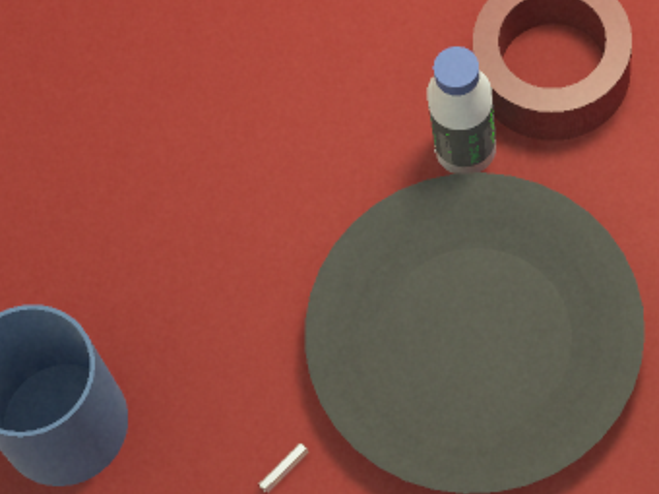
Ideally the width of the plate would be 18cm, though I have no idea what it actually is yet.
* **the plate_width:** 23cm
